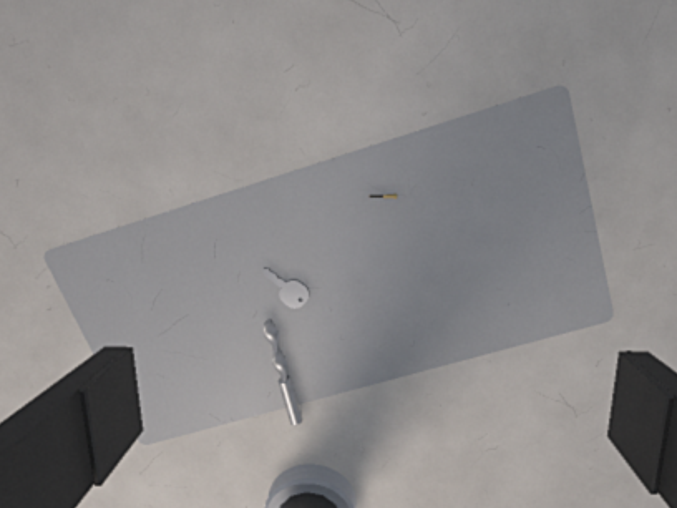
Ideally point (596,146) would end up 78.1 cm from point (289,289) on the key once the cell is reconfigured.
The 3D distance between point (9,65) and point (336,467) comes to 45.5 cm.
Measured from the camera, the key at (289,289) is 39.8 cm away.
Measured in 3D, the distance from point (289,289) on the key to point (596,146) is 28.2 cm.
